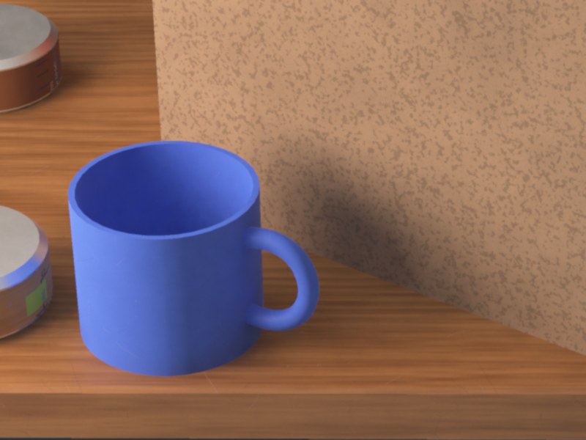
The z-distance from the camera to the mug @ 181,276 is 37.1in.
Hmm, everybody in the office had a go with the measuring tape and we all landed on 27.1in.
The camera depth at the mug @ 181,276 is 27.1in.
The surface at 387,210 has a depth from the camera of 29.1in.
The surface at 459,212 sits 28.3in from the camera.
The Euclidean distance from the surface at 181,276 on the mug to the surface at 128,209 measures 2.5in.
